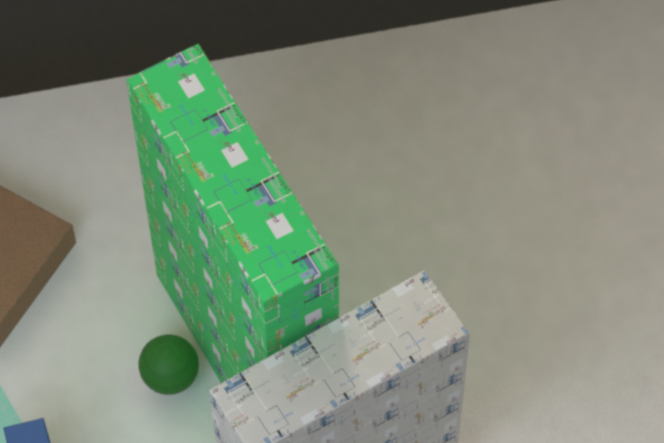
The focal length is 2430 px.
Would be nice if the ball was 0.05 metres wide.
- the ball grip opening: 0.04 metres.
